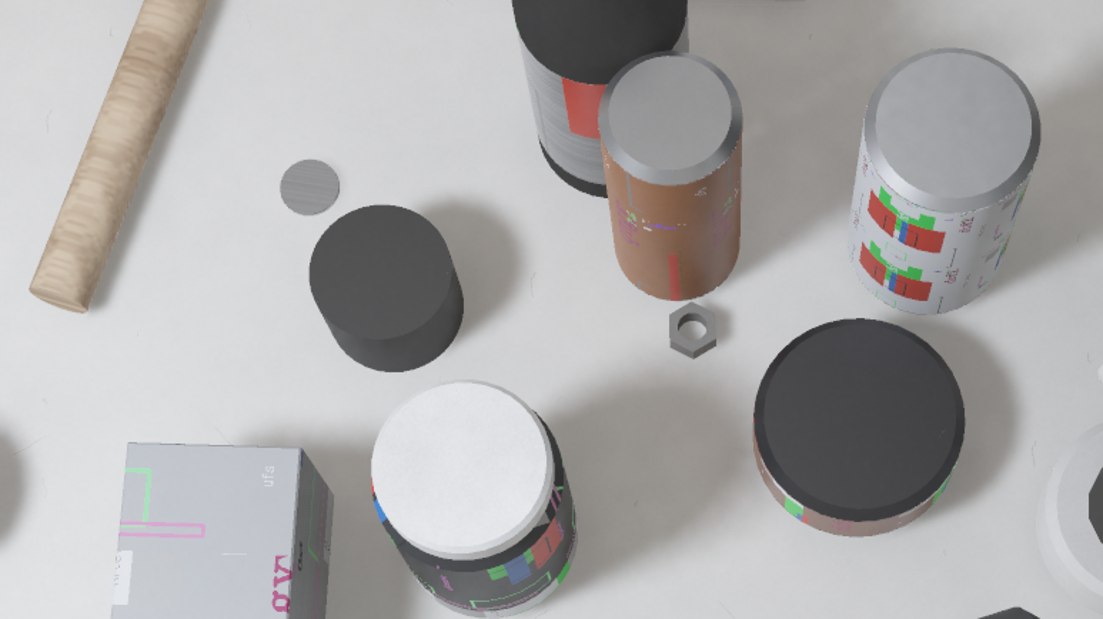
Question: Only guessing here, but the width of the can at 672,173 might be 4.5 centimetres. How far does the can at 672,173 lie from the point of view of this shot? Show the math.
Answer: Actual size ≈ 5.1 cm
Edges: (605, 176), (741, 176)
Apparent size = 741 - 605 = 136 px
Focal length ≈ 2220 px
Distance = focal length · actual size / apparent size = 2220 · 5.1 / 136 = 83.2 cm
